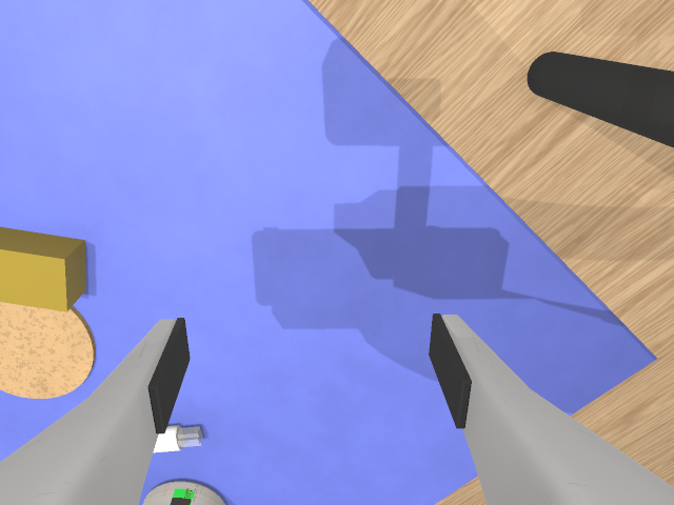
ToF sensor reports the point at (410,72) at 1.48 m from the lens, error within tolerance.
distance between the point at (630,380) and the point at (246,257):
2 m
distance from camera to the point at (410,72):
1.48 m
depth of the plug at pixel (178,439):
0.48 m
